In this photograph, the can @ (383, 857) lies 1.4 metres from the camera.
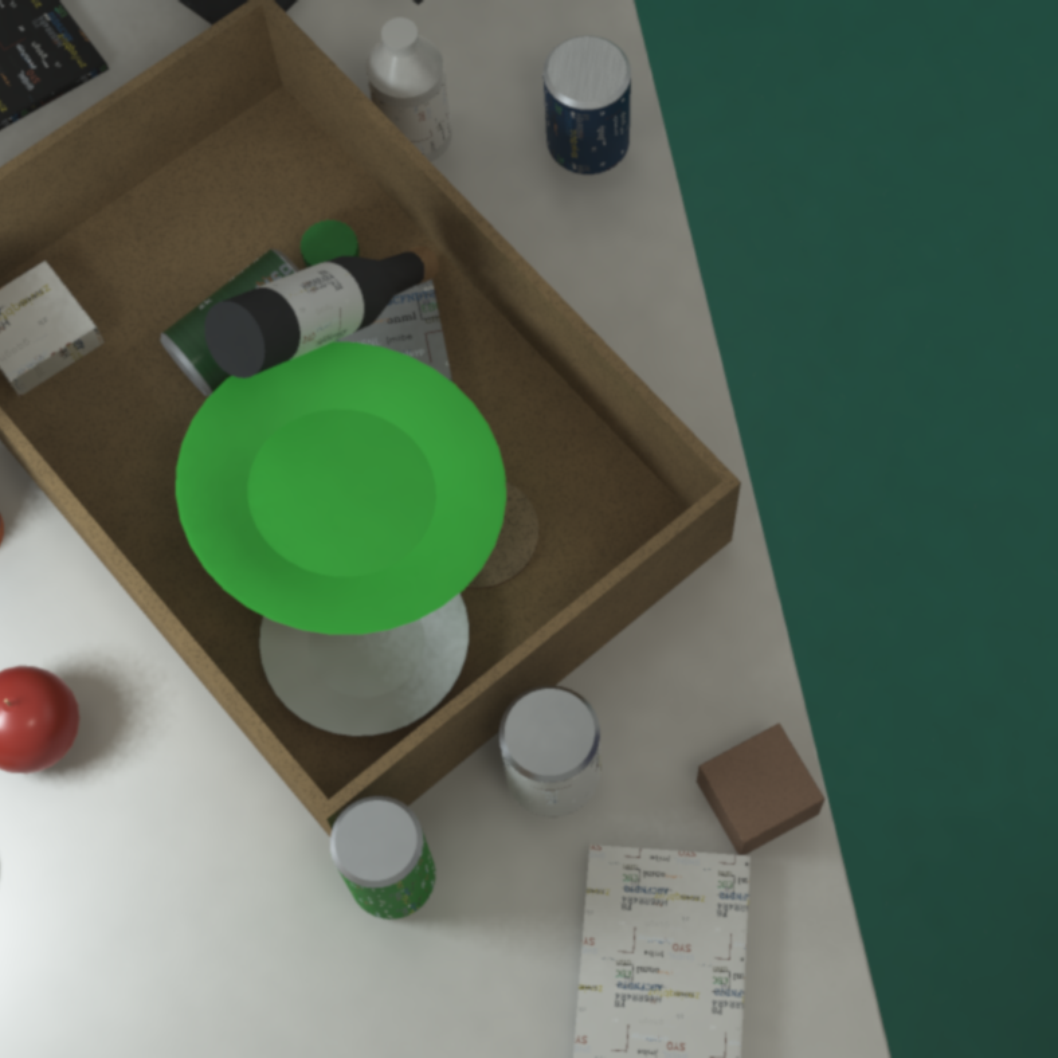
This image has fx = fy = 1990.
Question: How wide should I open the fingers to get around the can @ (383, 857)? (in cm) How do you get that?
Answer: Distance from the camera = 140.0 cm, as given
Endpoints: (342, 878), (425, 837)
Apparent size = √((425 - 342)² + (878 - 837)²) = 93 px
Actual size = distance from the camera × apparent size / focal length = 140.0 × 93 / 1990 = 6.5 cm
